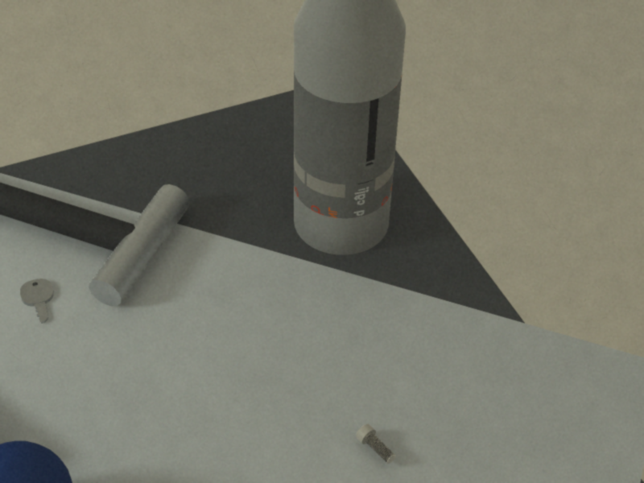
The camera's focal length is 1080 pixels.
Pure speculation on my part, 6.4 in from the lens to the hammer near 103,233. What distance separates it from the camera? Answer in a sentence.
The hammer near 103,233 sits about 32.1 in away.
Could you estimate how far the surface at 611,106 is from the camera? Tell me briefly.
Close to 95.2 in.
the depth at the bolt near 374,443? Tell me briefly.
About 27.8 in from the camera.
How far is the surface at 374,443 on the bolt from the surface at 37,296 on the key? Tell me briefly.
Approximately 10.9 in.
